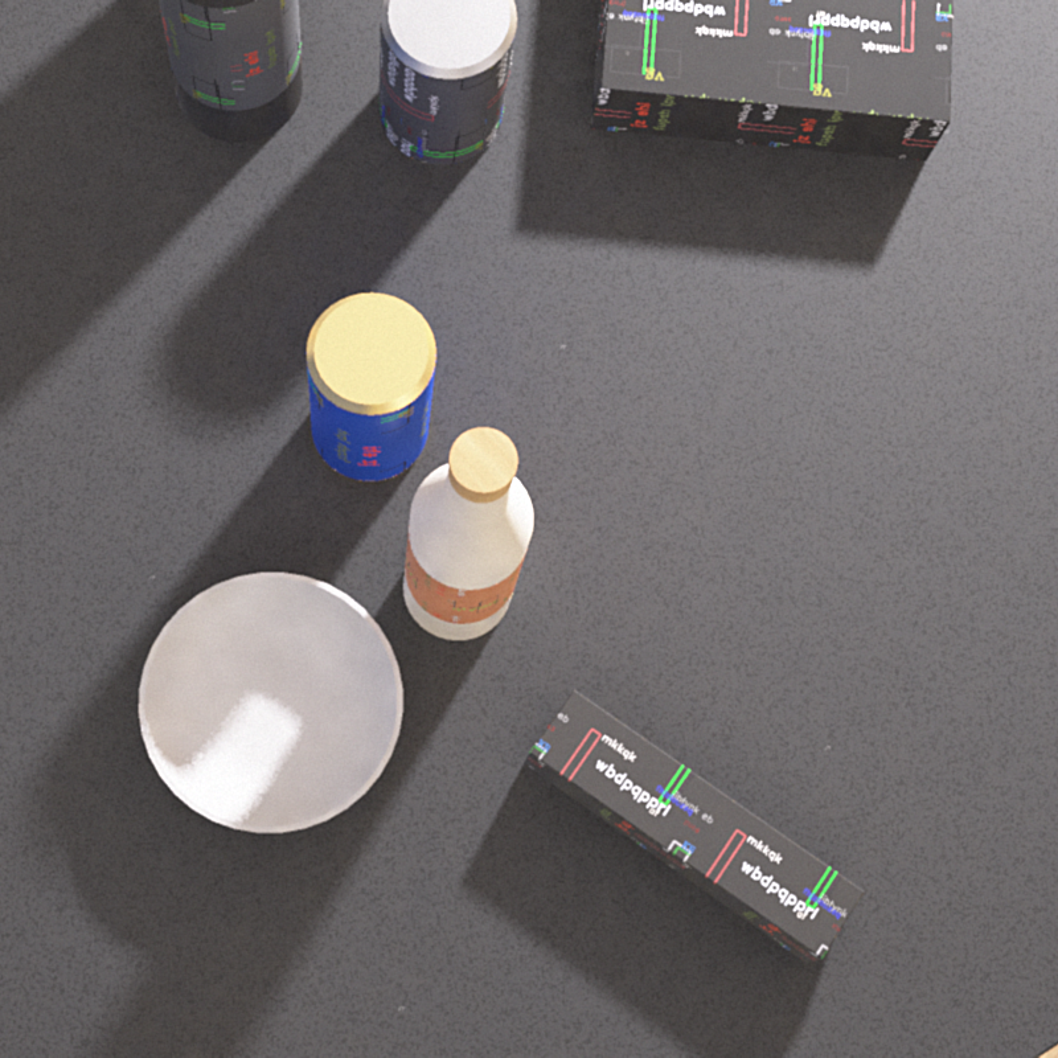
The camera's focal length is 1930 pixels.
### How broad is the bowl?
13.9 centimeters

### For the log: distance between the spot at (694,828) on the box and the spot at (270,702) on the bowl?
23.6 centimeters

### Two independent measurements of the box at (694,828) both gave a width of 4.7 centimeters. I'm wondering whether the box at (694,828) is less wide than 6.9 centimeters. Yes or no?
Yes

